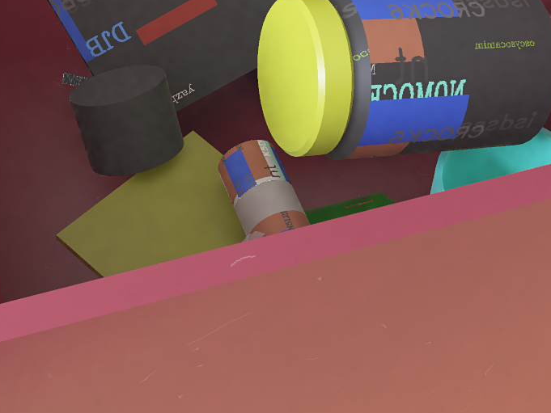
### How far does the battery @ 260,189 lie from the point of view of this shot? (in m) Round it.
0.52m

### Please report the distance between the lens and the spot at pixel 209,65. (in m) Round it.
0.61m

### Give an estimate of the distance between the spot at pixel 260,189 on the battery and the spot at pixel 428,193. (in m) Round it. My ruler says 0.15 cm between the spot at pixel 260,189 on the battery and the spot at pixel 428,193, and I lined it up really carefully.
I think there's been a mix-up: it looks like 0.15m, not 0.15 cm.

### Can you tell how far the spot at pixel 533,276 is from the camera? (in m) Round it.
0.44m

